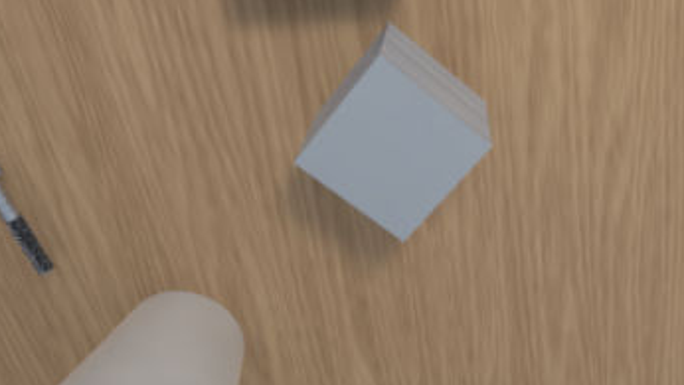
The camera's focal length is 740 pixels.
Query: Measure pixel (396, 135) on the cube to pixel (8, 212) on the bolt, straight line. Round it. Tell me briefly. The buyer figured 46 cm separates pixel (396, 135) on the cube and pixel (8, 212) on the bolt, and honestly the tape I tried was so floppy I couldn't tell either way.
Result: Approximately 18 cm.
